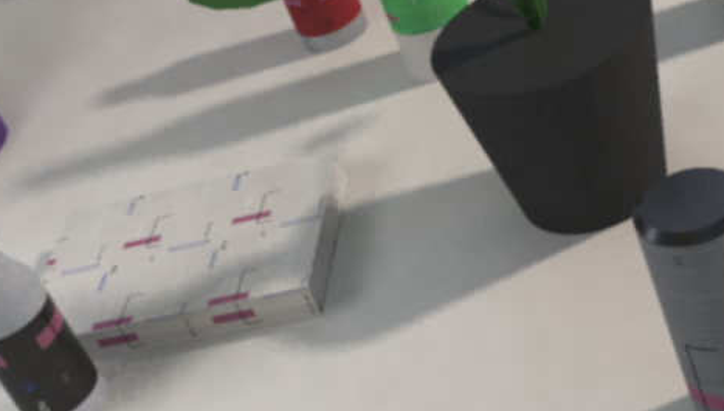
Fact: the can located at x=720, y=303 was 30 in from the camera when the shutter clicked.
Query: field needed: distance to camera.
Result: 30 in
